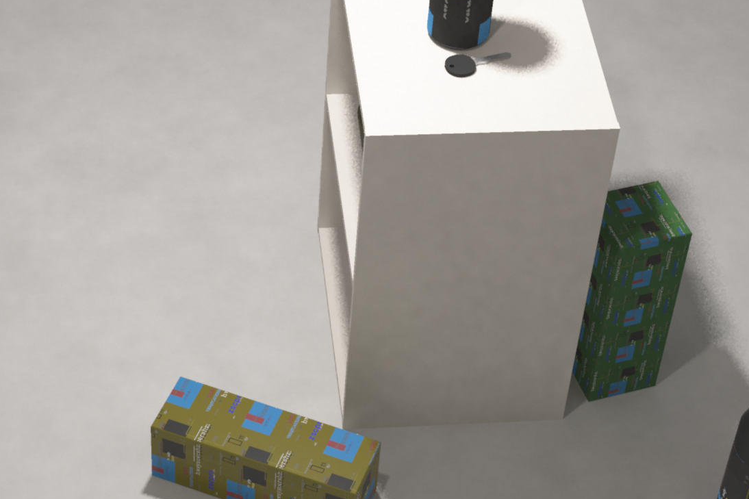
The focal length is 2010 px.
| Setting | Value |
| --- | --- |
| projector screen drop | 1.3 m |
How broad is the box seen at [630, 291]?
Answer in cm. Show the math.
Depth ≈ 182.4 cm
Edges: (589, 284), (675, 301)
Span in the image = √((675 - 589)² + (301 - 284)²) = 88 px
Real span = depth · span in the image / focal length = 182.4 · 88 / 2010 = 8.0 cm
